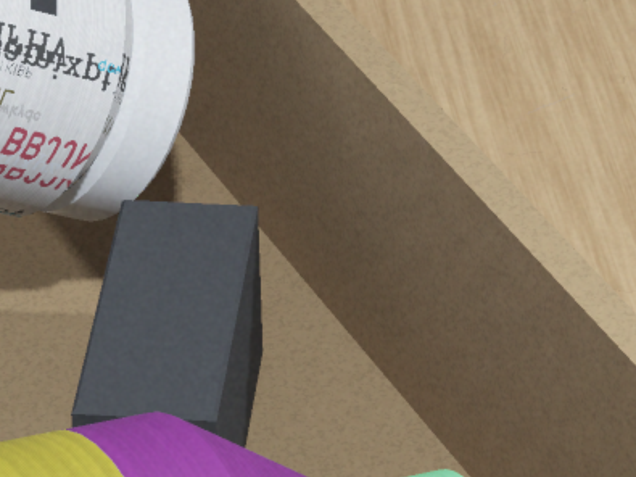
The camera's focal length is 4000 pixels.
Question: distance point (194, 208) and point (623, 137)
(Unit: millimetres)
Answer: 132 mm

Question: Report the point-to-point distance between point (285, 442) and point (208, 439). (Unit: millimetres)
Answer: 156 mm

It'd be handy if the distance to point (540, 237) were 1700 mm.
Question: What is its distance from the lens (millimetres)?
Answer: 754 mm

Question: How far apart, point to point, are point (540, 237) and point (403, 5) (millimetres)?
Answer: 208 mm

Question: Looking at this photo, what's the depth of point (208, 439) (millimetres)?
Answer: 664 mm

